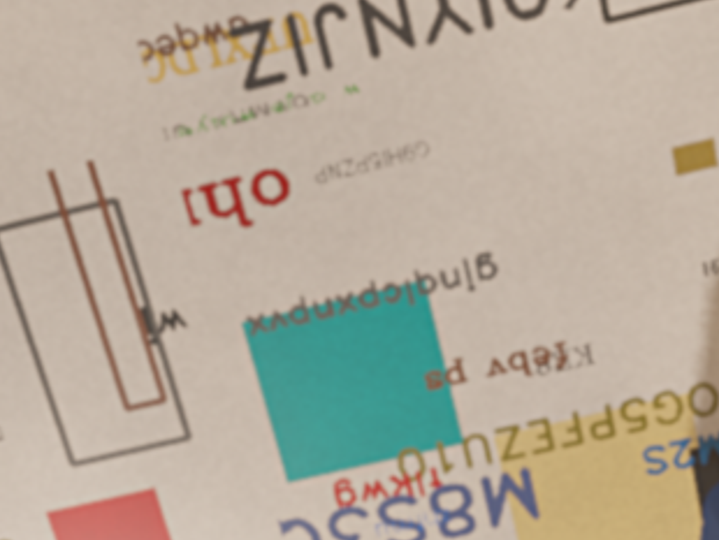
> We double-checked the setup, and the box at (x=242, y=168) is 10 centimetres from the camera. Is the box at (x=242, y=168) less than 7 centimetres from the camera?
no
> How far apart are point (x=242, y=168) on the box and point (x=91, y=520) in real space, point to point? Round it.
It comes to 4 centimetres.
